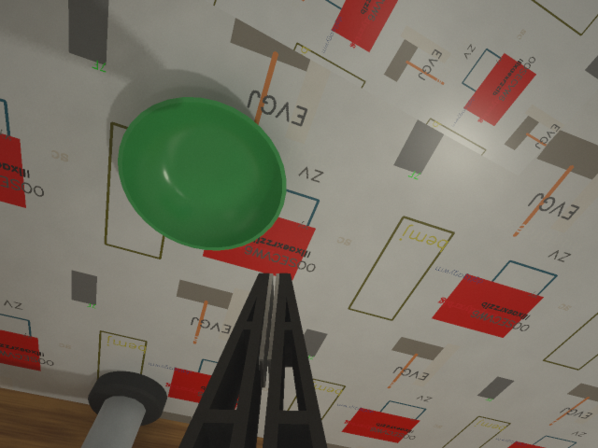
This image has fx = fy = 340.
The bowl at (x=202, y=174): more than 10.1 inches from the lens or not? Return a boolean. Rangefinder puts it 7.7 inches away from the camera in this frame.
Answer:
False
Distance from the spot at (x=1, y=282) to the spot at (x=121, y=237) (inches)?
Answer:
About 4.2 inches
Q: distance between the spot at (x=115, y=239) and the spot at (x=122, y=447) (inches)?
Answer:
About 6.8 inches
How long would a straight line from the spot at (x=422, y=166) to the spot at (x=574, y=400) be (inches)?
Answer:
About 11.4 inches
